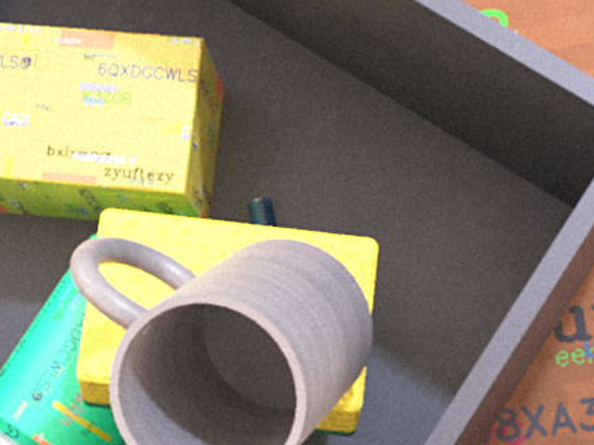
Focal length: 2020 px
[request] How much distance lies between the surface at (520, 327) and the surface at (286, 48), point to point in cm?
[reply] 24.4 centimetres
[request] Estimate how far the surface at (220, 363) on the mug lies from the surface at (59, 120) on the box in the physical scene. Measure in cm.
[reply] 13.2 centimetres
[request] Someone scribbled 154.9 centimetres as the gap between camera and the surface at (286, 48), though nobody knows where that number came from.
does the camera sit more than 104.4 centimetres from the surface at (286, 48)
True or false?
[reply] false
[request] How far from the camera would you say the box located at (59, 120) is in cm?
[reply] 81.6 centimetres
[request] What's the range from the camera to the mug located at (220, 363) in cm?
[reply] 75.3 centimetres
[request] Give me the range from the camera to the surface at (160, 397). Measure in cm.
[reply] 69.7 centimetres
